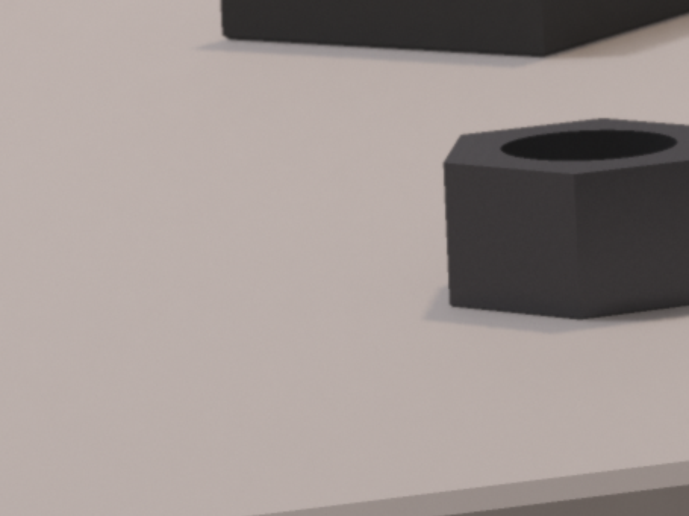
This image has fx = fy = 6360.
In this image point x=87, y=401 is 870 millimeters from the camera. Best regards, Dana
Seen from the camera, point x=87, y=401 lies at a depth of 870 millimeters.
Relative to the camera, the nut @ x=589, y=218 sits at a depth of 906 millimeters.
